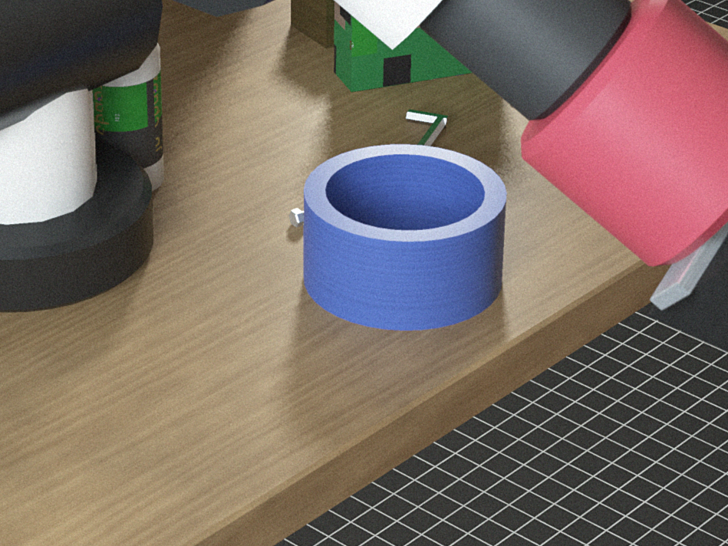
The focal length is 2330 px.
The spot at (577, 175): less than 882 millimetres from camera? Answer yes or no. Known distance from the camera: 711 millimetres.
Yes.
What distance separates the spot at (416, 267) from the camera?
Approx. 1004 millimetres.
